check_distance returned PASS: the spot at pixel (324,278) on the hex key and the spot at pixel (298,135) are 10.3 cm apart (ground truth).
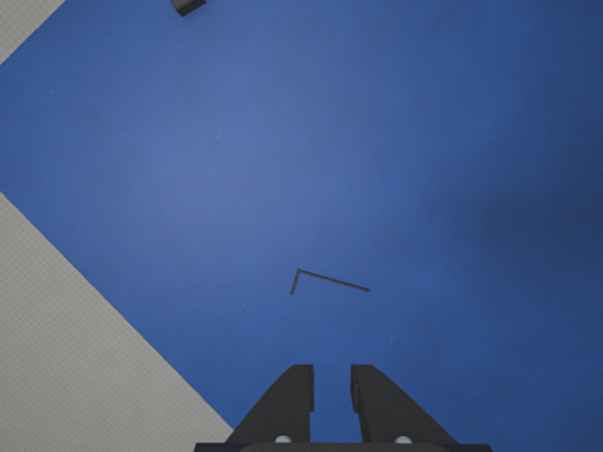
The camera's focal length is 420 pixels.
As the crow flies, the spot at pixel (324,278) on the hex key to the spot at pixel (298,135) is 10.3 cm.
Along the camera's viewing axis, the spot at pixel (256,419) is 10.5 cm out.
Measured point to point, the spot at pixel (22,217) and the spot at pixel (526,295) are 82.1 cm apart.
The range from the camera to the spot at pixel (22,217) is 77.3 cm.
